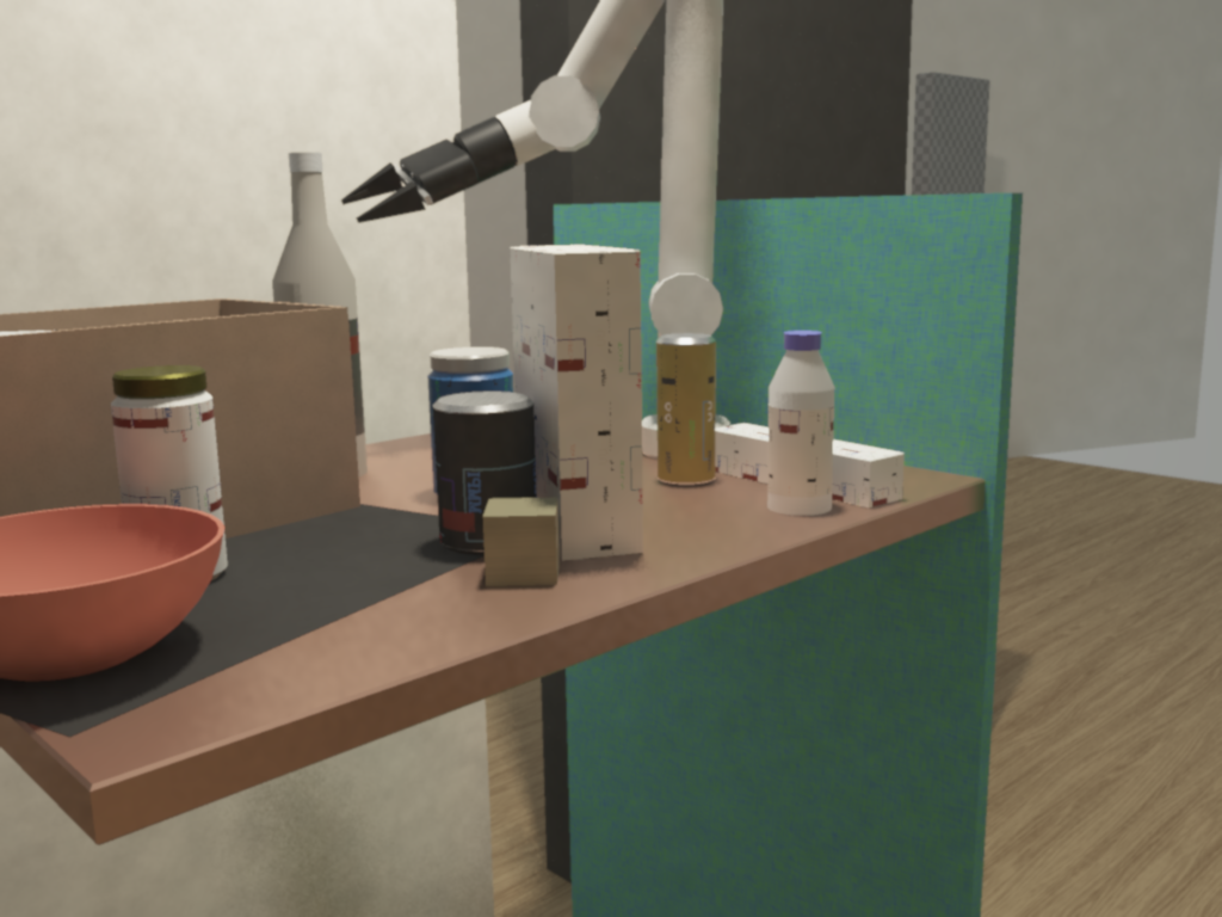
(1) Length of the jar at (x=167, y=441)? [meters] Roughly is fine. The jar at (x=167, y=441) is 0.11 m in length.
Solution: 0.11 m
